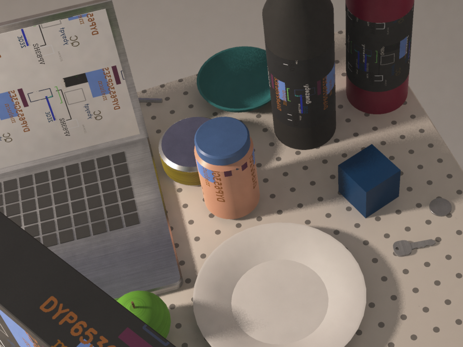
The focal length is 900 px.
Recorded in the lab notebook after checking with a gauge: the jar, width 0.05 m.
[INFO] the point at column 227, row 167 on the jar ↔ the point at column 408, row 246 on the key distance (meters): 0.174
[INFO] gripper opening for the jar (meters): 0.05
